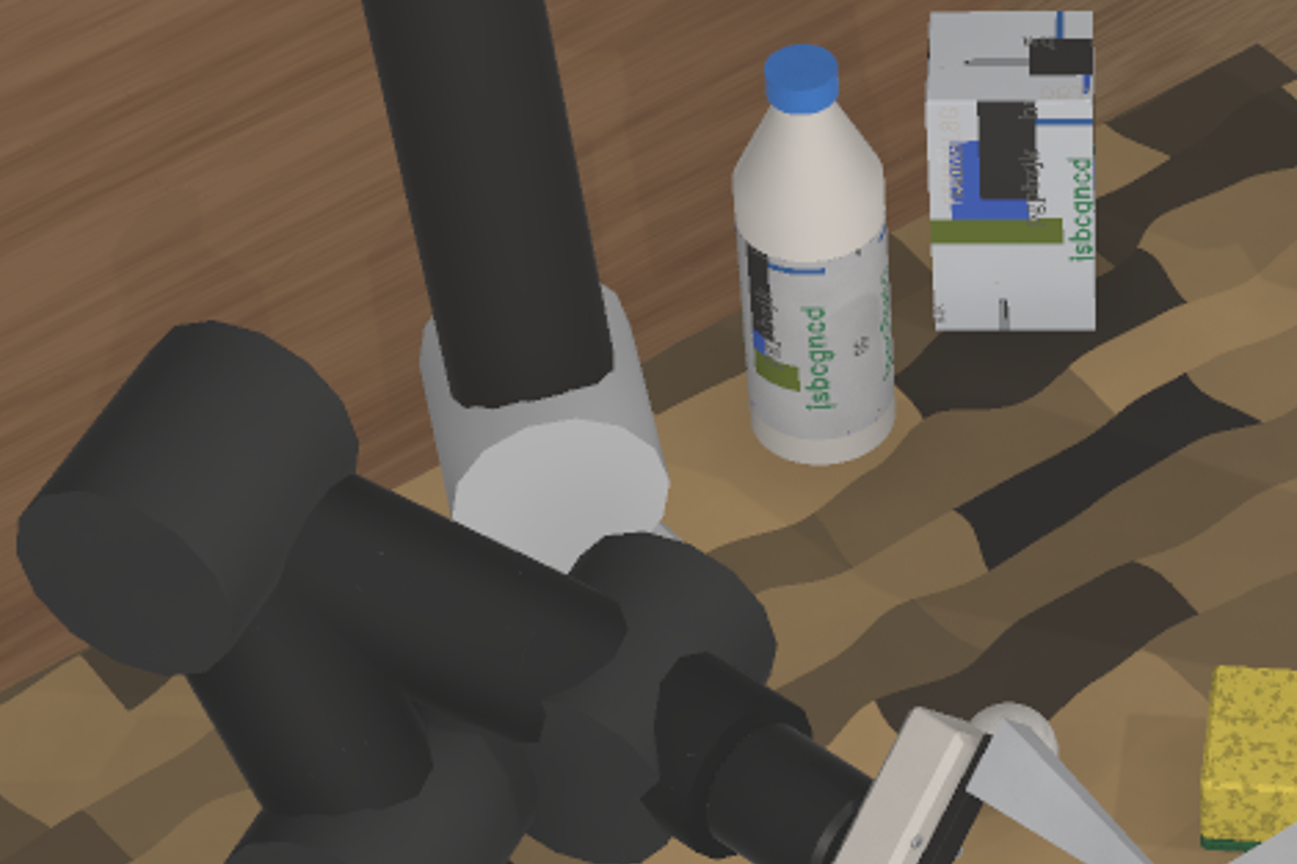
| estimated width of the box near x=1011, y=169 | 0.07 meters |
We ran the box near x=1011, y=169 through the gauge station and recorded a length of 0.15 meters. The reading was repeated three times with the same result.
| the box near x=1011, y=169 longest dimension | 0.15 meters |
